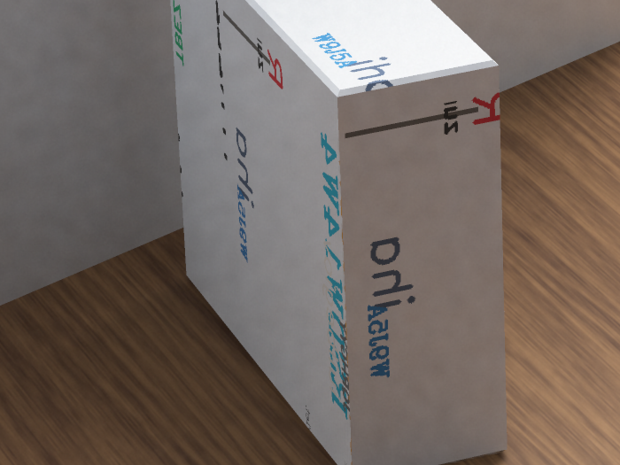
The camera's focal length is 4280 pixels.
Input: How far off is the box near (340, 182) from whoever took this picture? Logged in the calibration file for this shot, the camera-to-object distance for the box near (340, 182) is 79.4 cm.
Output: 79.4 cm
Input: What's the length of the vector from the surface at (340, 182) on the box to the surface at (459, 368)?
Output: 5 cm
